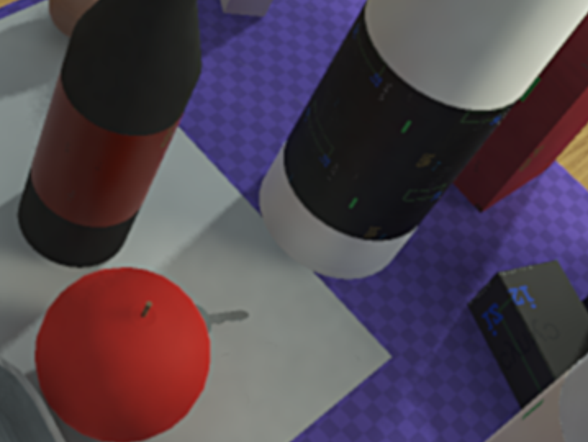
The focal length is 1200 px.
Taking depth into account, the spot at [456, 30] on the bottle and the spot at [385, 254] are 18 cm apart.
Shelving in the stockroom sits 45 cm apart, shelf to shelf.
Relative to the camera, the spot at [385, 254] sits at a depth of 67 cm.
